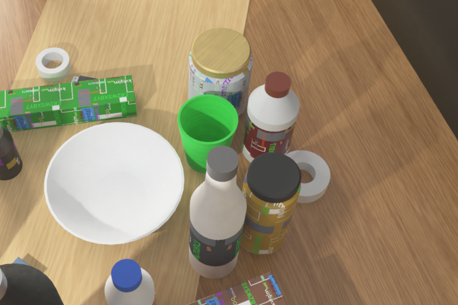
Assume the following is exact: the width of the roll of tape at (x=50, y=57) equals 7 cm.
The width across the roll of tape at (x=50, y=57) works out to 7 cm.
